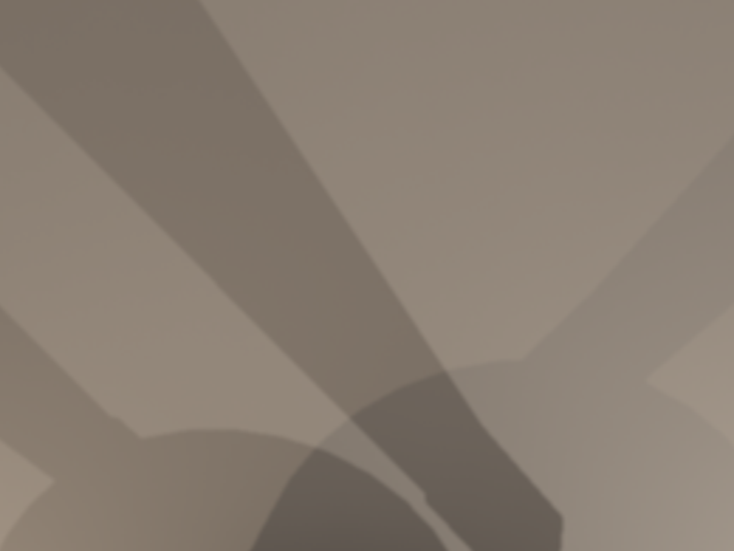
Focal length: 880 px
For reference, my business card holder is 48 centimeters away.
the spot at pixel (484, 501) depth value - 13 centimeters.
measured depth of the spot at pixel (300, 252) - 12 centimeters.
